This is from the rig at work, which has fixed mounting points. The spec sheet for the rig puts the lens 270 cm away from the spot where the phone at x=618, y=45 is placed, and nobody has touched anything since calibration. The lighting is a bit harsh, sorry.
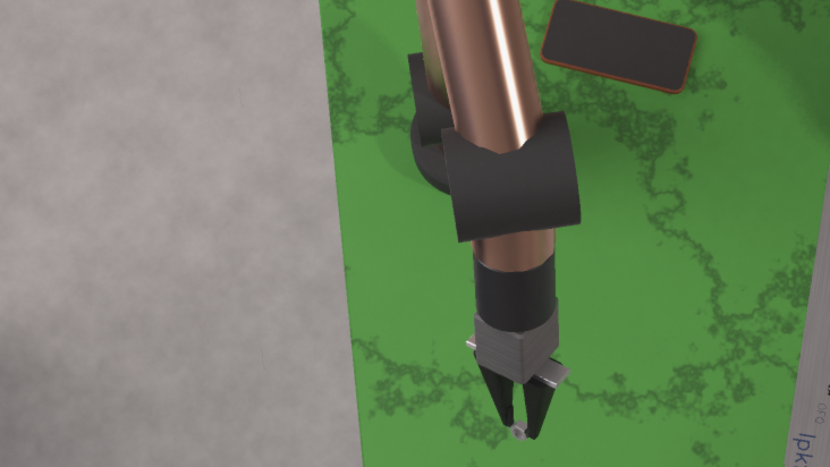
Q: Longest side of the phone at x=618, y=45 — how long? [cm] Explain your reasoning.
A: Distance from the camera = 270.0 cm (given)
Opposite edges: (546, 28), (690, 63)
Size in the image = √((690 - 546)² + (63 - 28)²) = 148 px
Focal length ≈ 2280 px
Real size = distance from the camera × size in the image / focal length = 270.0 × 148 / 2280 = 17.5 cm
